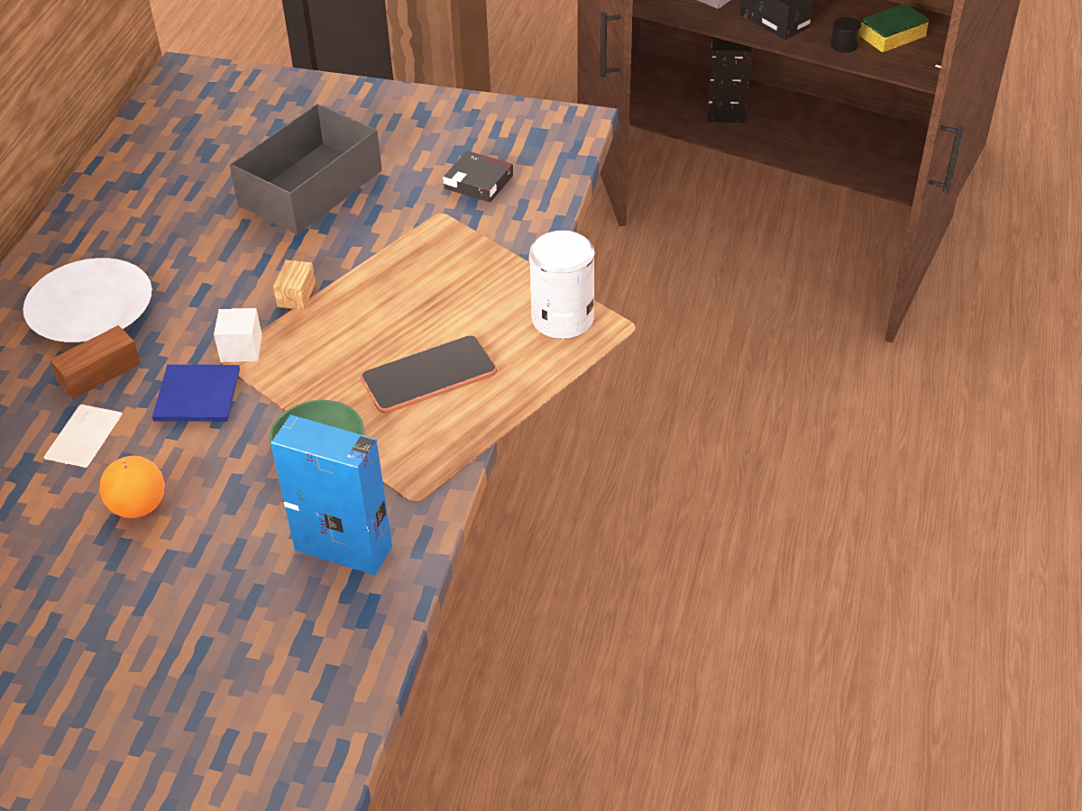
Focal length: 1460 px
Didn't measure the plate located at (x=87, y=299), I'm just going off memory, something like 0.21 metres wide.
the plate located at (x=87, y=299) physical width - 0.15 metres
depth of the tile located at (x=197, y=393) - 1.66 metres
